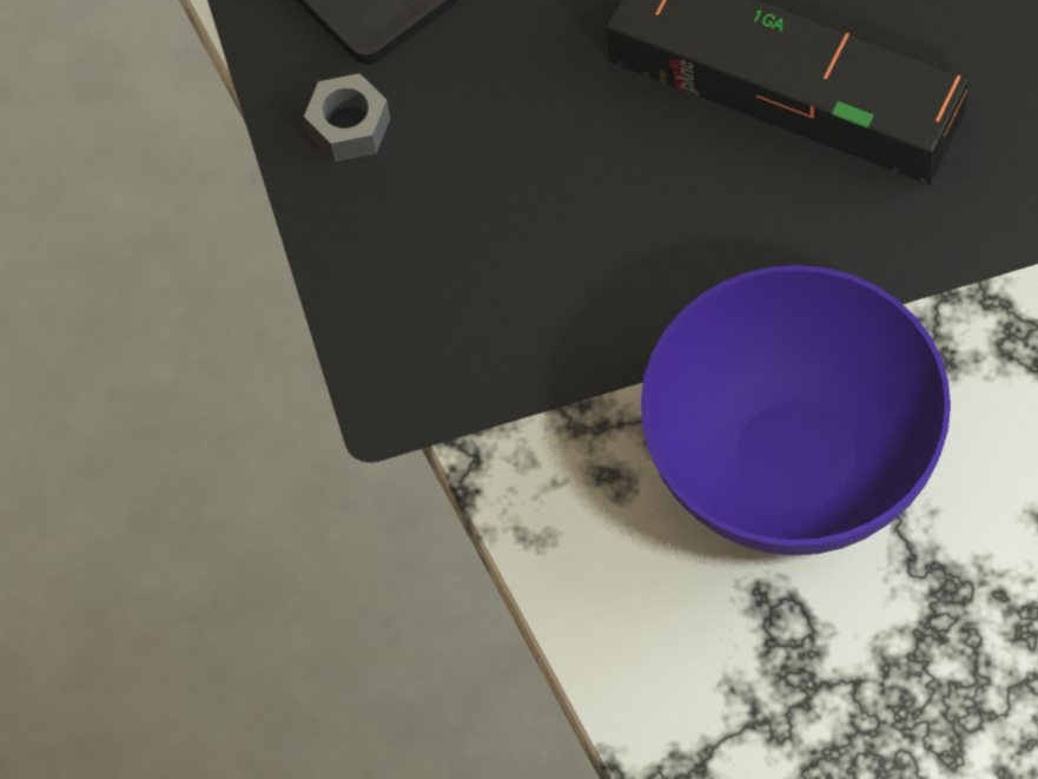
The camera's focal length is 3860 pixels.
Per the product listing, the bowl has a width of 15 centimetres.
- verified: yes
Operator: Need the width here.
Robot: 15 centimetres.
